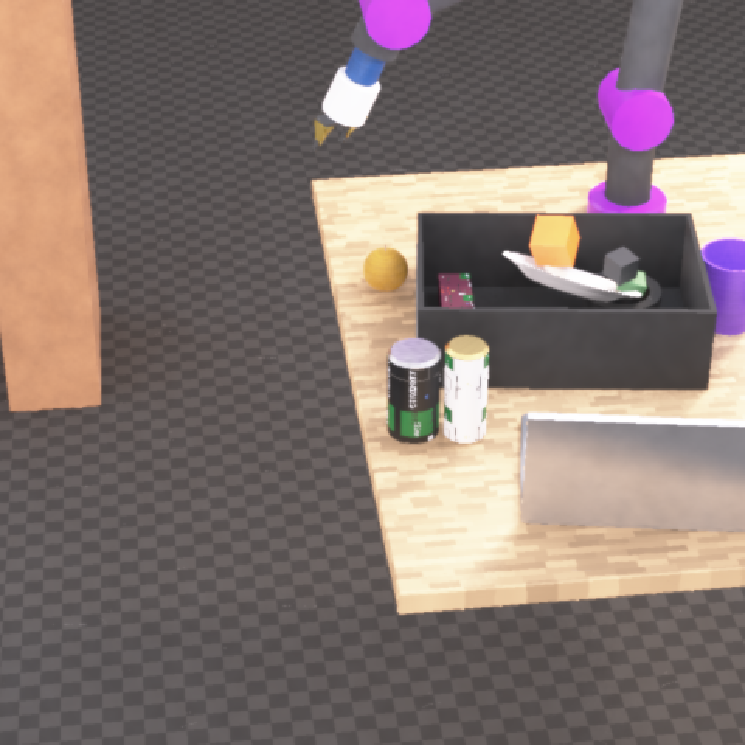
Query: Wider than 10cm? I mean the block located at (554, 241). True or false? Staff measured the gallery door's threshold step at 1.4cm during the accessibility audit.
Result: False.
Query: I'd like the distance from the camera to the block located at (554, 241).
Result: 258cm.
